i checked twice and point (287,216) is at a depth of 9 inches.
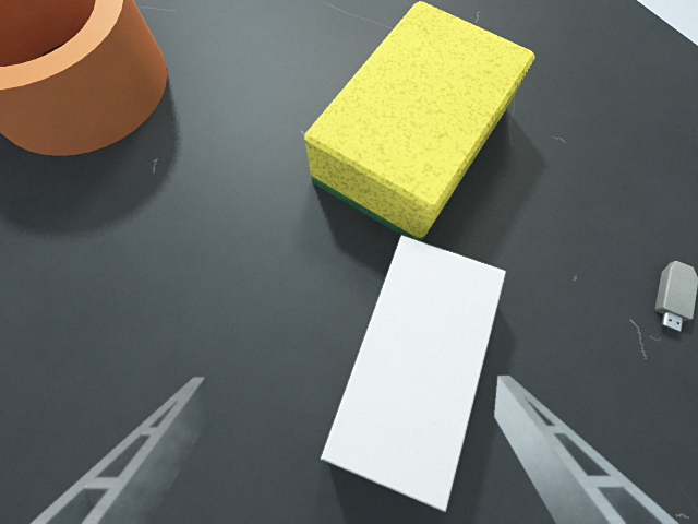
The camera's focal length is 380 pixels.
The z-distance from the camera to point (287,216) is 9 inches.
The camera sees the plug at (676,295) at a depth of 8 inches.
